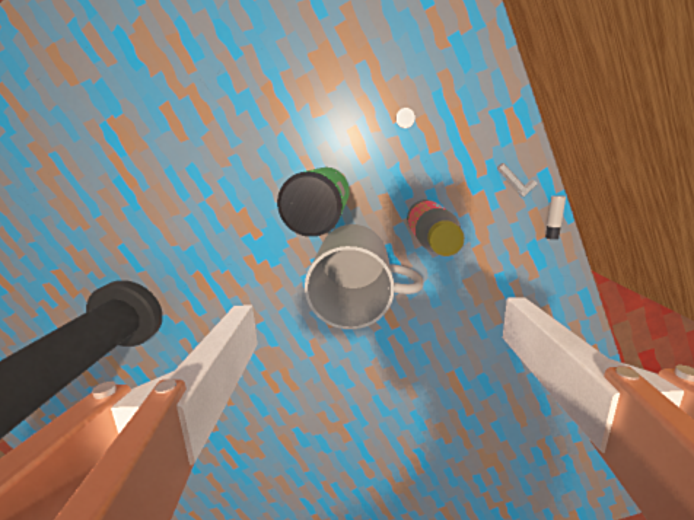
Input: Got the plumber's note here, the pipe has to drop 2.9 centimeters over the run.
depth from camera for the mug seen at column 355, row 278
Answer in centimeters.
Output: approx. 41.7 centimeters
